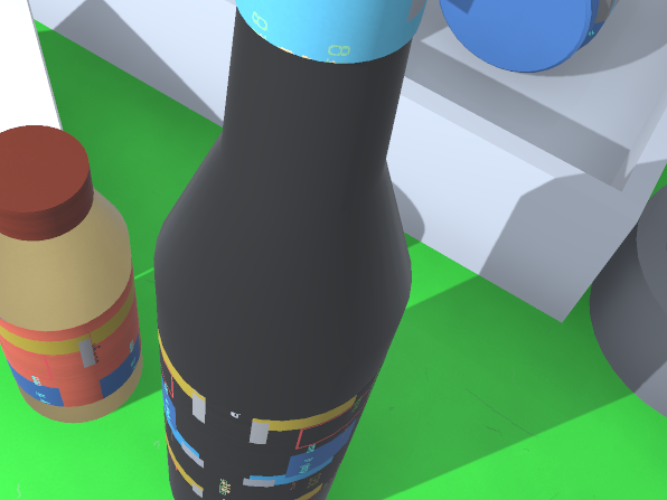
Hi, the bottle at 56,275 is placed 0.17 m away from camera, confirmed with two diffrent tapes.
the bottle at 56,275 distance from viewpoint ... 0.17 m
